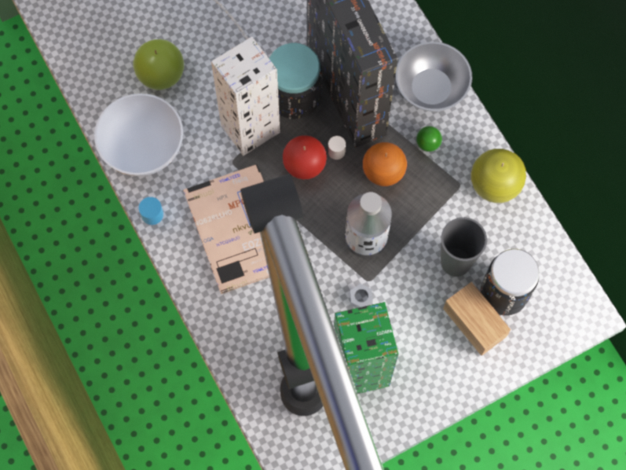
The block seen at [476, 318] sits 6ft from the camera.
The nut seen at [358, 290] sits 6.2ft from the camera.
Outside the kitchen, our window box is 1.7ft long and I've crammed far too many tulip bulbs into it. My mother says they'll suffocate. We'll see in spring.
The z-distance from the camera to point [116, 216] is 9.1ft.
